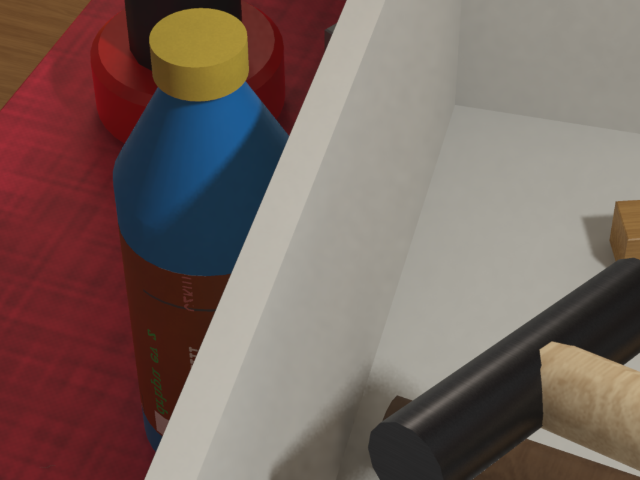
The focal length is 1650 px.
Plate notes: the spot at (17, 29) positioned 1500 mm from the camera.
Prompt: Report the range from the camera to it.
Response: 1500 mm

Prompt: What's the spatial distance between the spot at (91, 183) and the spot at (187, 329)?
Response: about 151 mm

